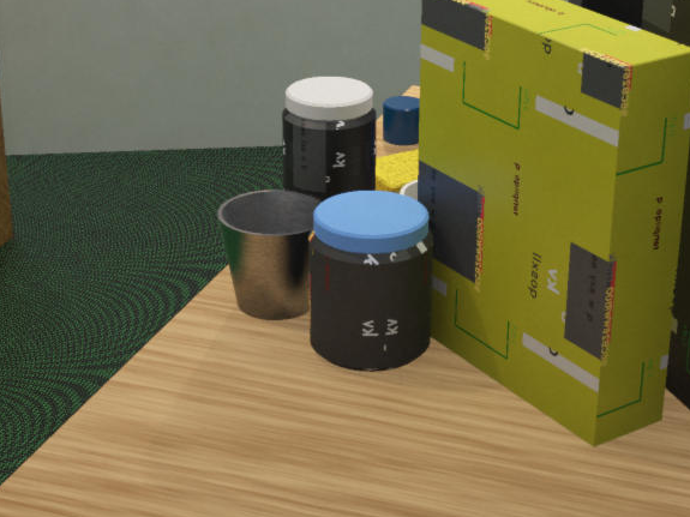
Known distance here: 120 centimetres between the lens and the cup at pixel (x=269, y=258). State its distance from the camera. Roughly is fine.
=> 120 centimetres
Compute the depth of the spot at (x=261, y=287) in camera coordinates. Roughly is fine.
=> 122 centimetres
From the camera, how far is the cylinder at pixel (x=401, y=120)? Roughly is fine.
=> 156 centimetres
